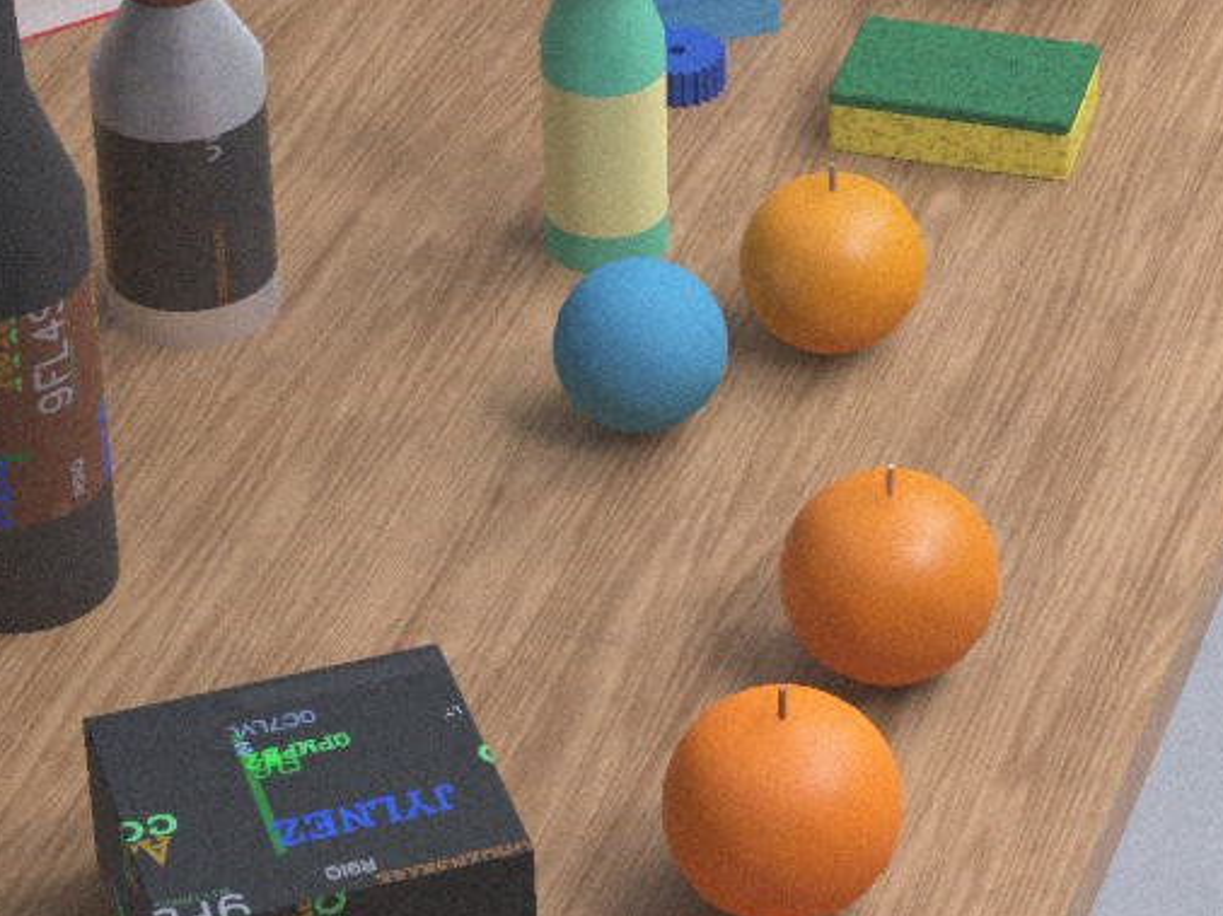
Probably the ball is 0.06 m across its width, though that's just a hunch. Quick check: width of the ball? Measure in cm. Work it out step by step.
Distance from the camera ≈ 145.2 cm
Edges: (554, 344), (726, 344)
Size in the image = 726 - 554 = 172 px
Focal length ≈ 4540 px
Real size = distance from the camera * size in the image / focal length = 145.2 * 172 / 4540 = 5.5 cm
